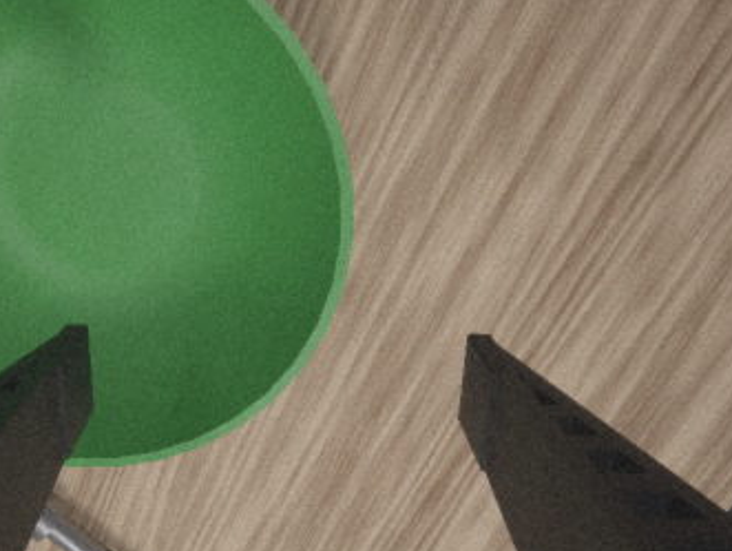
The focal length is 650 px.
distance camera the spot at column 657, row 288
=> 22.2 cm.
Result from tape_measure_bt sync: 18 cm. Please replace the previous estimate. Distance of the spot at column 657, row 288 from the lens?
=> 18 cm.
